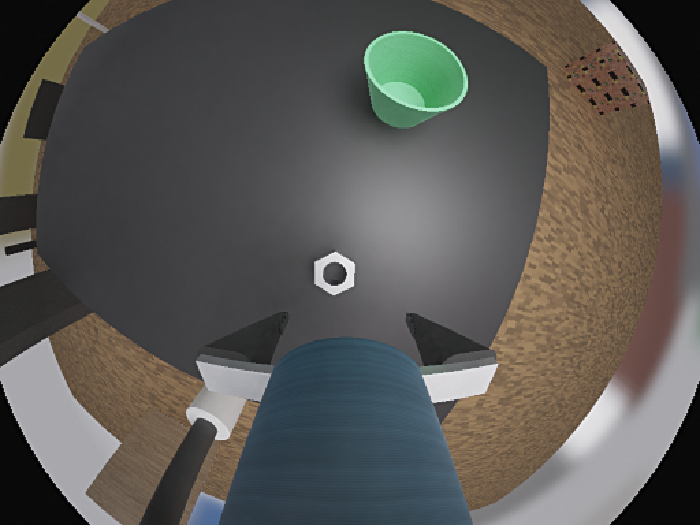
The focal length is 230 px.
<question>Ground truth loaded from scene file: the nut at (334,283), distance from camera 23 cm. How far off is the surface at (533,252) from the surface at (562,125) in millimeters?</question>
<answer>943</answer>
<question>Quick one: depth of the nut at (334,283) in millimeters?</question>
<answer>230</answer>
